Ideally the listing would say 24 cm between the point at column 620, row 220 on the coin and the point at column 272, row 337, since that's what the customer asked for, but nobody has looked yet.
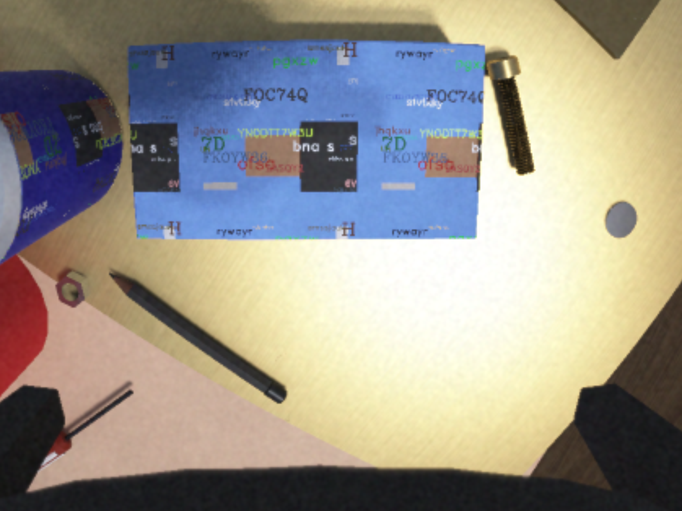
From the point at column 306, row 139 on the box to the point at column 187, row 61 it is 6 cm.
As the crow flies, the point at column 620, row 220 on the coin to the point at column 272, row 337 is 20 cm.
